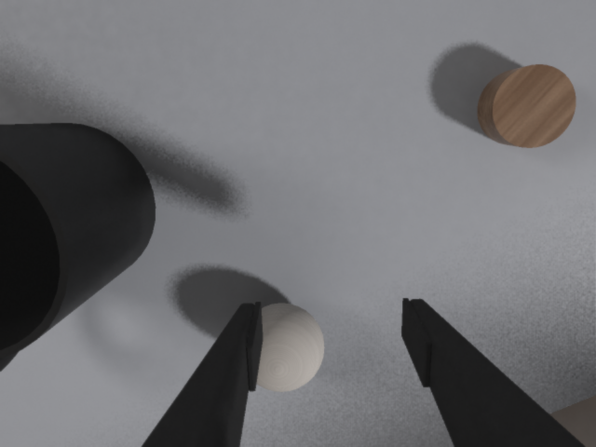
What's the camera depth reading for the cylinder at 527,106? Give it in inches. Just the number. 7.7
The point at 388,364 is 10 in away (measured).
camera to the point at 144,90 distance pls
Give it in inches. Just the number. 8.9
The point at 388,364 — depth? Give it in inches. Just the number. 10
